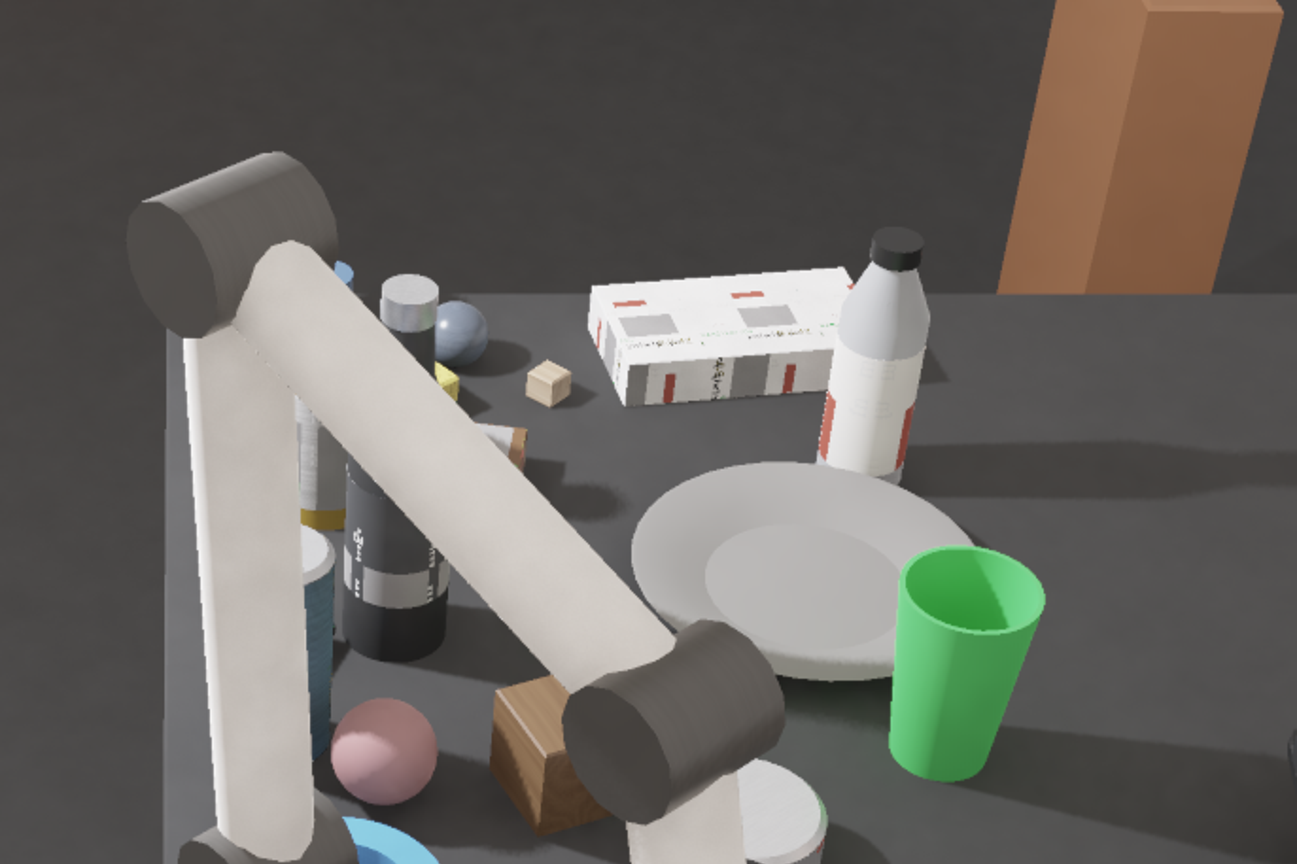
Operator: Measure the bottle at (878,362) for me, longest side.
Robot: approx. 0.16m
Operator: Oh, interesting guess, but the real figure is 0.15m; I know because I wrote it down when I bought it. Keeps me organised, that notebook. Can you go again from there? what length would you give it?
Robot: 0.15m
